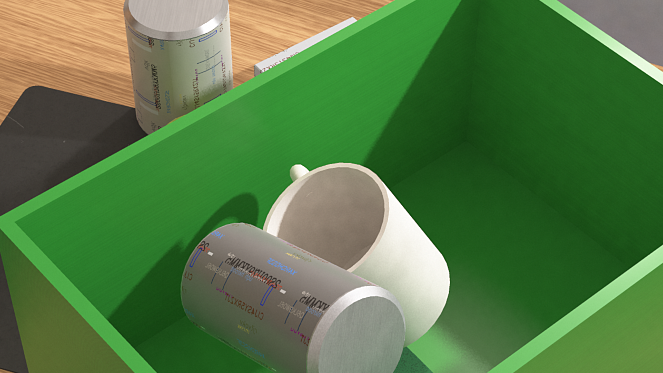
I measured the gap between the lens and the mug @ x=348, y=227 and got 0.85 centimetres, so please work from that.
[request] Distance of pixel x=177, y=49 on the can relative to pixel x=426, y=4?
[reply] 18.1 centimetres
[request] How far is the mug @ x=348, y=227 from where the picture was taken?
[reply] That 0.85 centimetres doesn't fit this picture. I'd estimate 94.6 centimetres.
